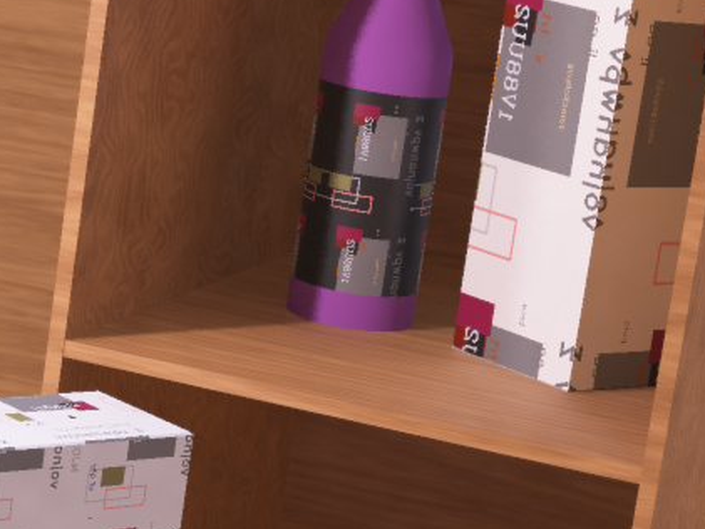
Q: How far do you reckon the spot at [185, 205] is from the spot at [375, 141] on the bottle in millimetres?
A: ~85 mm
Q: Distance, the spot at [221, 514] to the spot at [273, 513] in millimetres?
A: ~79 mm
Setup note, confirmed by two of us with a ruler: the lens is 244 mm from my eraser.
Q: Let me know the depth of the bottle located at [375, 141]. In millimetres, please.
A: ~1088 mm
